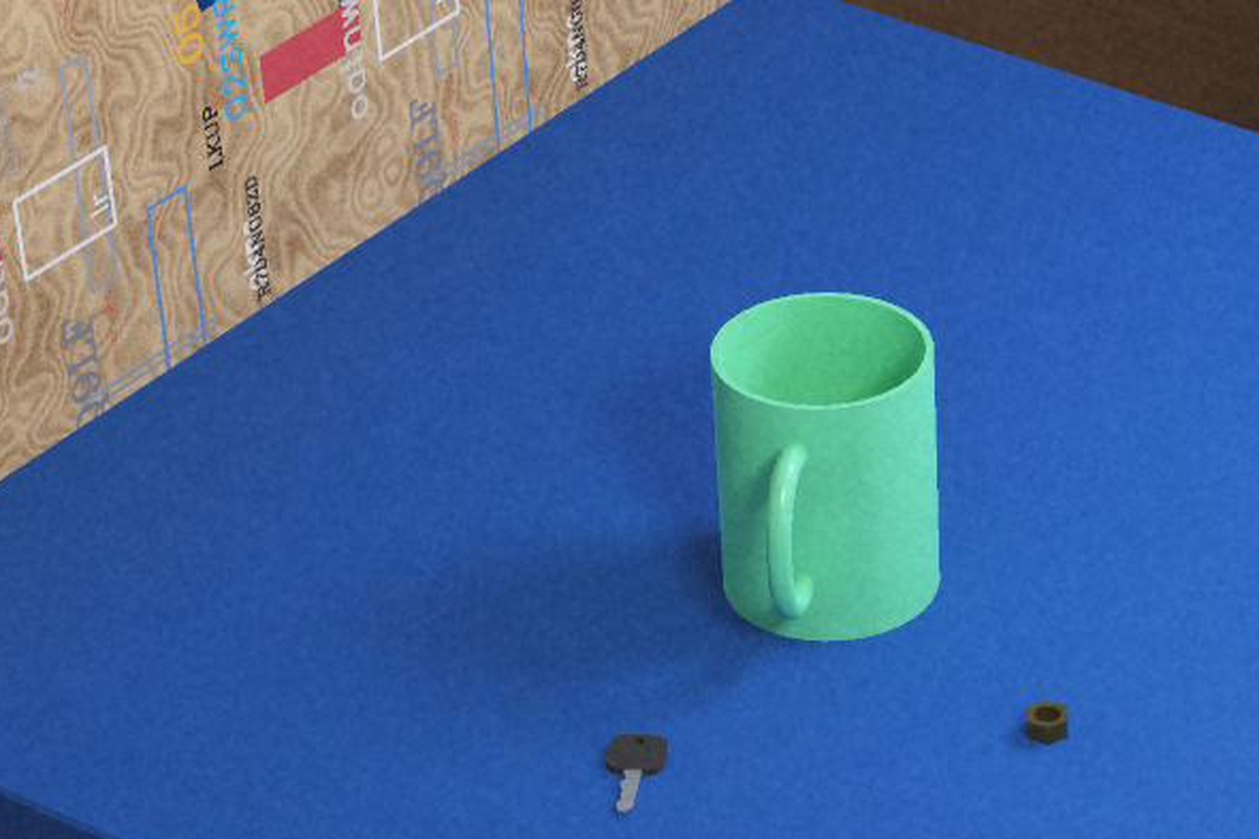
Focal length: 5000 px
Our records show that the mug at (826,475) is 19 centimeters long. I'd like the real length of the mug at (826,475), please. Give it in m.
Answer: 0.19m end to end.
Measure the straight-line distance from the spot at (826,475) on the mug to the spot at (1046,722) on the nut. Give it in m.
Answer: It comes to 0.18m.
